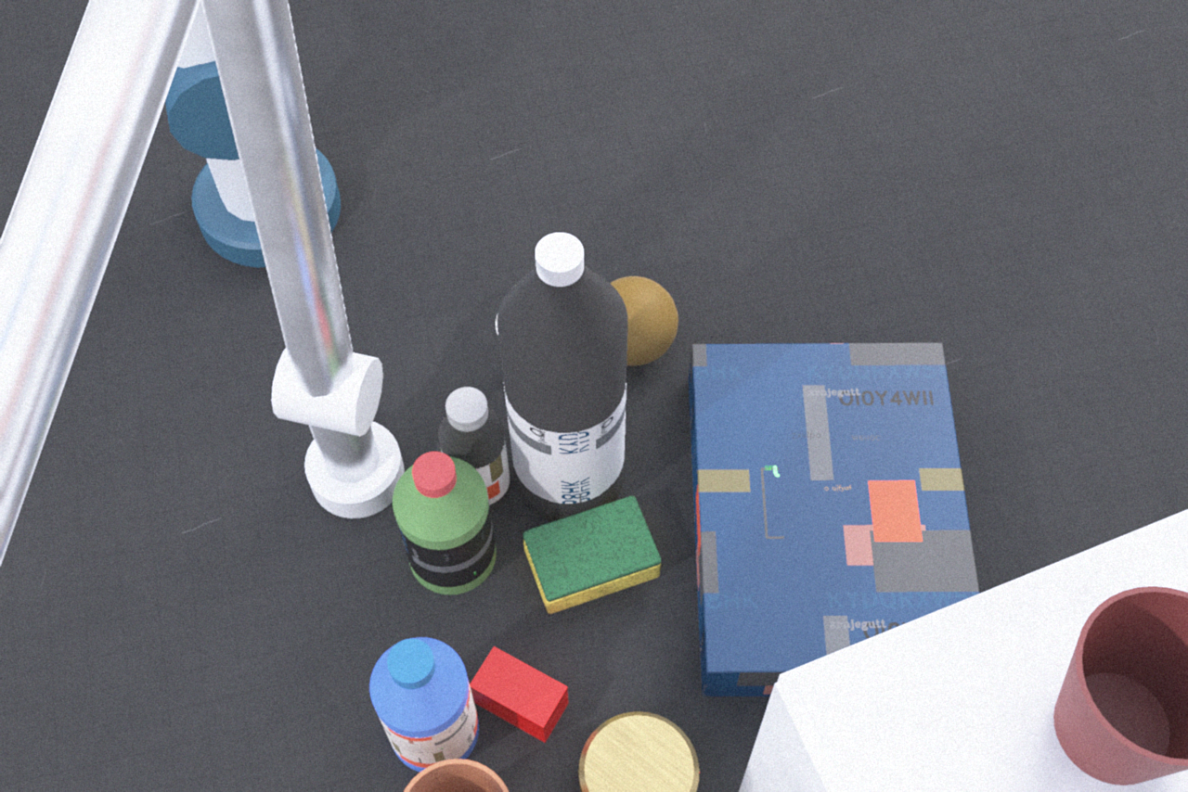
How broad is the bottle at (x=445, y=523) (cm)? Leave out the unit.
6.5
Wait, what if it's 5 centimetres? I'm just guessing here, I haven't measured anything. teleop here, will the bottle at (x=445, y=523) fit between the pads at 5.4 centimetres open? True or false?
false
